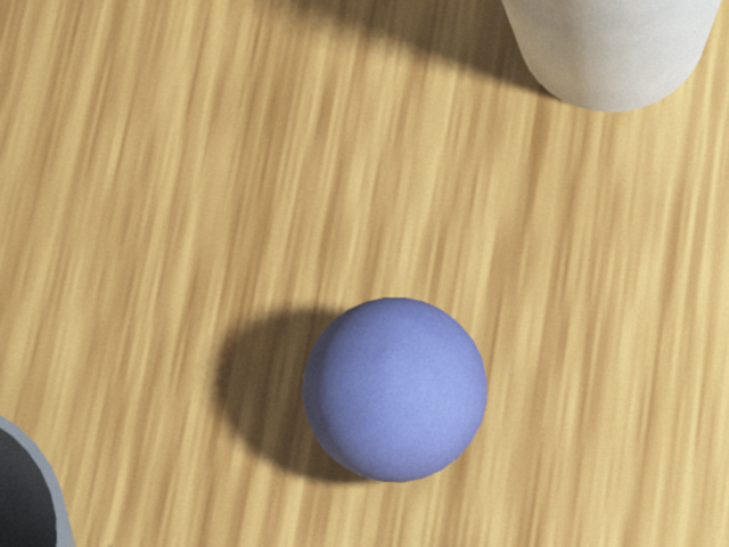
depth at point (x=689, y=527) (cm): 77
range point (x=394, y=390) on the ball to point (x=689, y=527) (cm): 11
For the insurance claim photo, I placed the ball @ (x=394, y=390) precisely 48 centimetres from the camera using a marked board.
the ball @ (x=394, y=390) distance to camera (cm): 48
